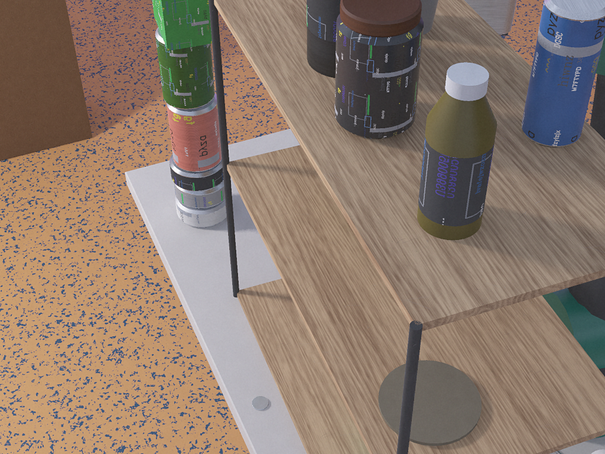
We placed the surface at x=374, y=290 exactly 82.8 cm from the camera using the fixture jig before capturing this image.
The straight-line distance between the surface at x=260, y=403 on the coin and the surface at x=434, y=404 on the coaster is 28.7 cm.
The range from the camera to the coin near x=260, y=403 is 97.7 cm.
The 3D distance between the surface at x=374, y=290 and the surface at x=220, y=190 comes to 37.7 cm.
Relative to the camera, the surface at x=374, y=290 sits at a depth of 82.8 cm.
